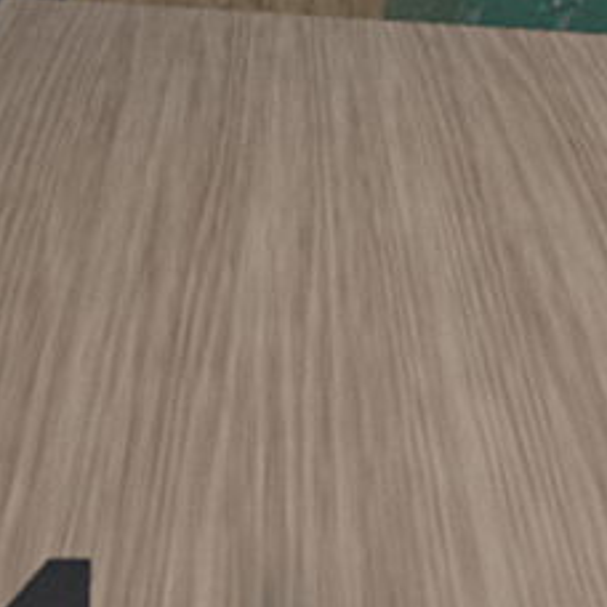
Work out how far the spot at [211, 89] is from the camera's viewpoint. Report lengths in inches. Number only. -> 24.7
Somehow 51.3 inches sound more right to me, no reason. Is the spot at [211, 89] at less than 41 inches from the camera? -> yes
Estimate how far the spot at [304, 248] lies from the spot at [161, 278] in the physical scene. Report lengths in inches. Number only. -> 4.7
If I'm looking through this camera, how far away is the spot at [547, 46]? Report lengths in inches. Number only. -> 29.8
